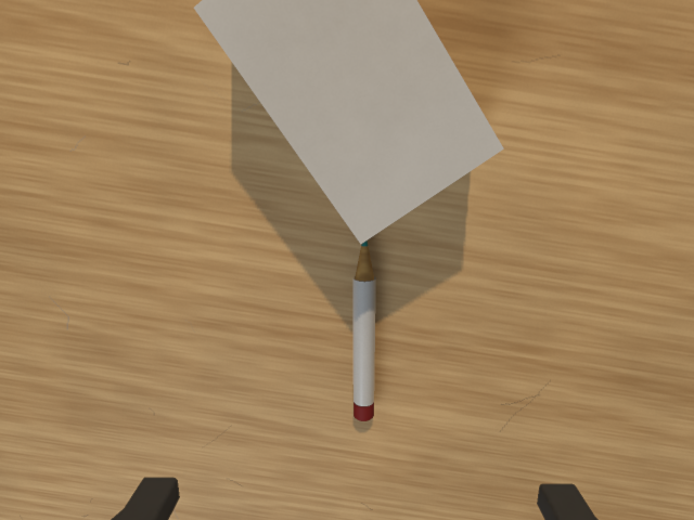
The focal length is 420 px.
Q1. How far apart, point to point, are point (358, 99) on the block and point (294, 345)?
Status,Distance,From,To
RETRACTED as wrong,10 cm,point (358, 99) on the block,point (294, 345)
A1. 13 cm

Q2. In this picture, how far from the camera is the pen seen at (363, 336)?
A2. 20 cm

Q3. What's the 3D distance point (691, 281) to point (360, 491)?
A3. 20 cm

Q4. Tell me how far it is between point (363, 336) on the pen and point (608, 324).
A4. 12 cm

